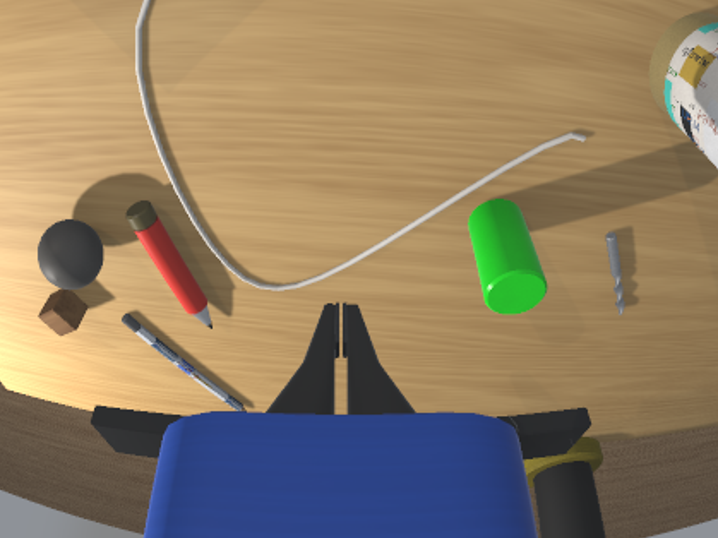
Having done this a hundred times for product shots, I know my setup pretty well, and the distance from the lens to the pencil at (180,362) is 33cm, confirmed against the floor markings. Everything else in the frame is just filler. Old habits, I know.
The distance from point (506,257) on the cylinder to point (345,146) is 9cm.
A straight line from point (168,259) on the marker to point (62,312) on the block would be 11cm long.
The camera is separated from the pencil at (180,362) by 33cm.
